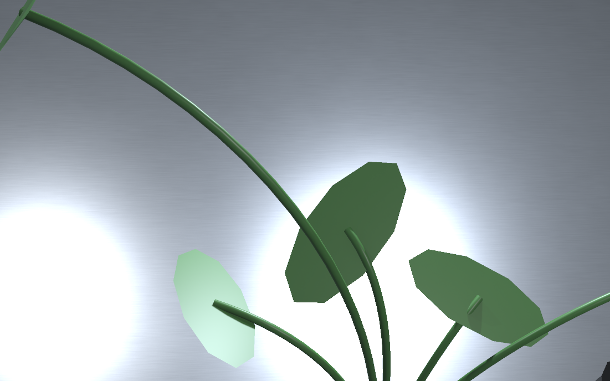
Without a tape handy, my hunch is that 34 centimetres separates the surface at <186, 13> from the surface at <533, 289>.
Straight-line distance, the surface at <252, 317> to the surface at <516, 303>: 14 centimetres.
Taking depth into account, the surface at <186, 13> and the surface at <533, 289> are 50.2 centimetres apart.
